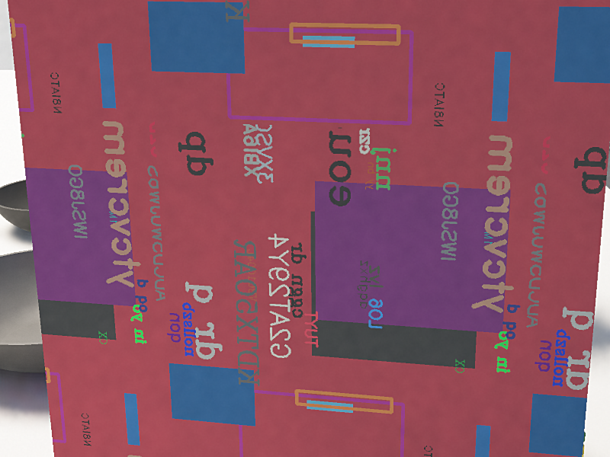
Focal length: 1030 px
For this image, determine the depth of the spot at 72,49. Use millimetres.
381
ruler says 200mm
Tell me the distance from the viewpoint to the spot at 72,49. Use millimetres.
200
